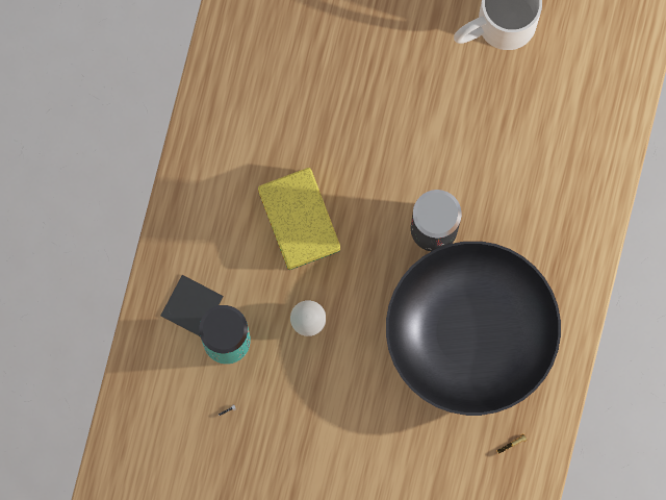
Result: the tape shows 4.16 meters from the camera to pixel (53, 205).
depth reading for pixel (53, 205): 4.16 meters
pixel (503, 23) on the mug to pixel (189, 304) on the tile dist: 0.38 meters
